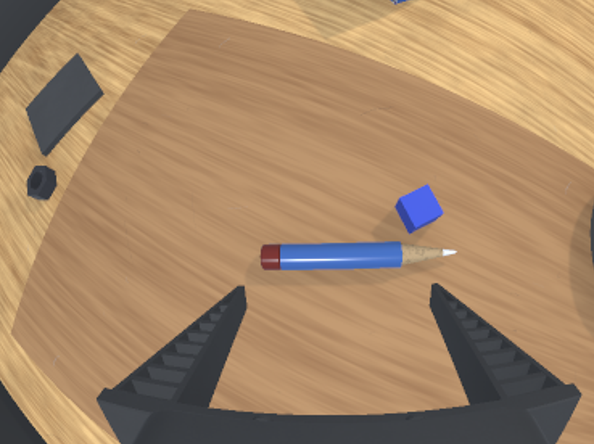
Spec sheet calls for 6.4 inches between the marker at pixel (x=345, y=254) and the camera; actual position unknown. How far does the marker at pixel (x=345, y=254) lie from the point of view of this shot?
9 inches
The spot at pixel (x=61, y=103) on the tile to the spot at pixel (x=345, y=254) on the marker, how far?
13.8 inches
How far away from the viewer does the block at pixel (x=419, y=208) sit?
8.8 inches
